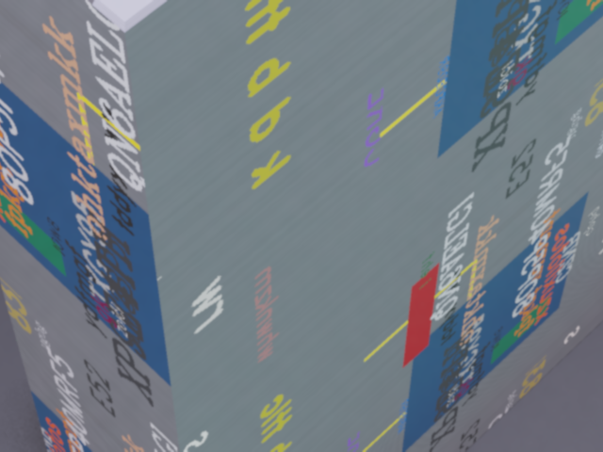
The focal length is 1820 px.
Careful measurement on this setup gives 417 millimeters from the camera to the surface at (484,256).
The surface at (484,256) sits 417 millimeters from the camera.
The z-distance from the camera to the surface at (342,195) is 330 millimeters.
